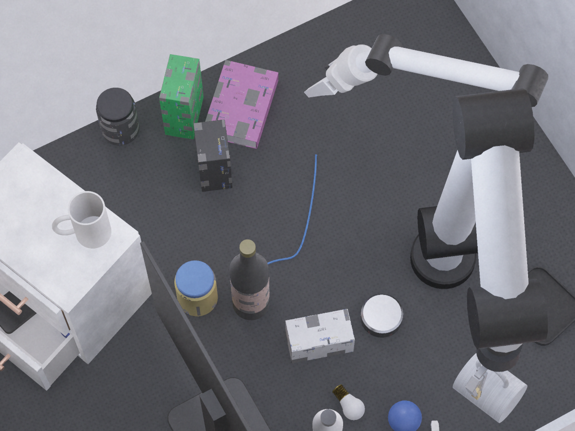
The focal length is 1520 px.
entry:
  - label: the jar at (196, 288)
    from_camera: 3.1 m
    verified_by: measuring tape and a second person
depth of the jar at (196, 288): 3.1 m.
